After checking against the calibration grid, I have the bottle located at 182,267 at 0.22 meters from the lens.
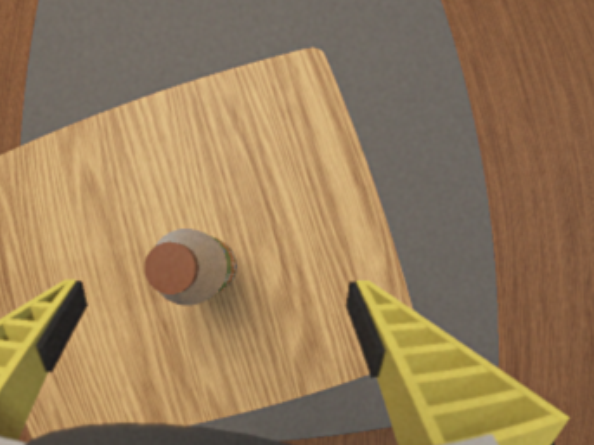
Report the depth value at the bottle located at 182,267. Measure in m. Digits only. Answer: 0.22
